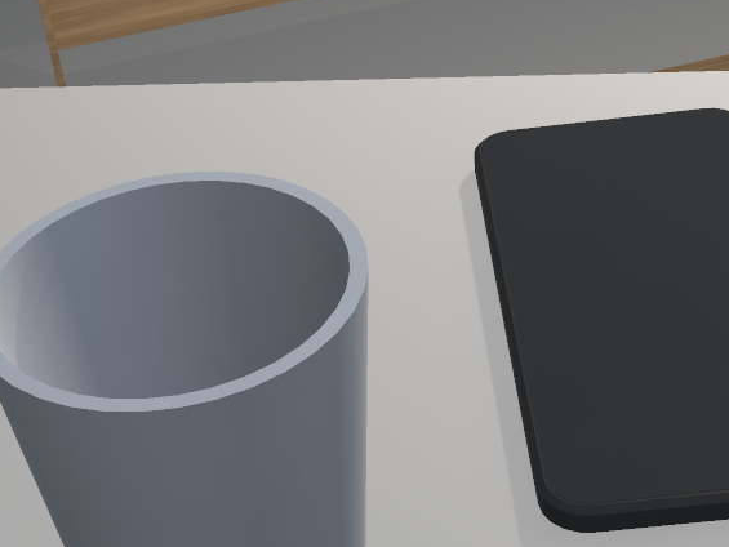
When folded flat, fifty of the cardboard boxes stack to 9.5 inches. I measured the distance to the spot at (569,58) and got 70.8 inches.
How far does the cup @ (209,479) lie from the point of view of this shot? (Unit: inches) about 10.4 inches
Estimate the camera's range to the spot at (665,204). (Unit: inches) about 17.4 inches
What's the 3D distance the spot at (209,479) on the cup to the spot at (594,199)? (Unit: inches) about 8.2 inches
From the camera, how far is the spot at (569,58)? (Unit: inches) 70.8 inches
